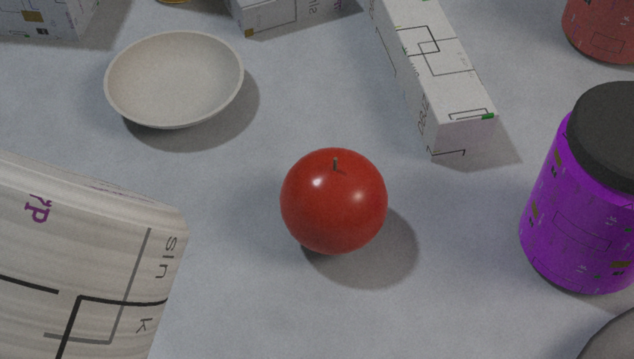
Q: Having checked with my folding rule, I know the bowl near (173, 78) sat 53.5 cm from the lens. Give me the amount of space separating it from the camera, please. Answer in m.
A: 0.535 meters
